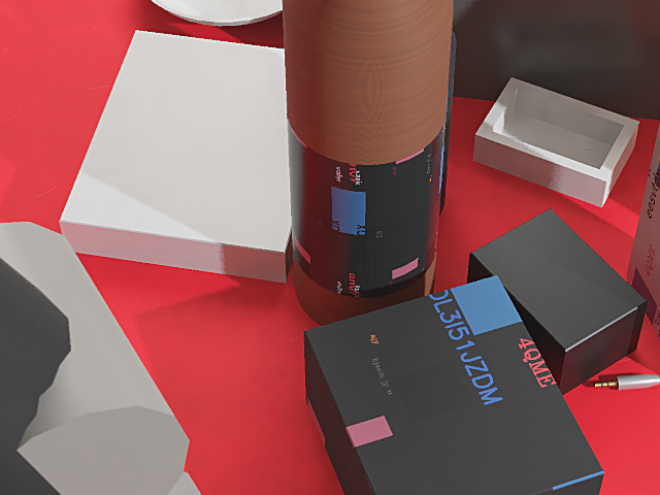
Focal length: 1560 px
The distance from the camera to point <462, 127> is 106.5 cm.
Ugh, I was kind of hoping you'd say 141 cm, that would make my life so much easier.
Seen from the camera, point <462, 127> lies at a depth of 106.5 cm.
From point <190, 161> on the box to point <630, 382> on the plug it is 31.1 cm.
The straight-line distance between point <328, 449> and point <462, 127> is 27.8 cm.
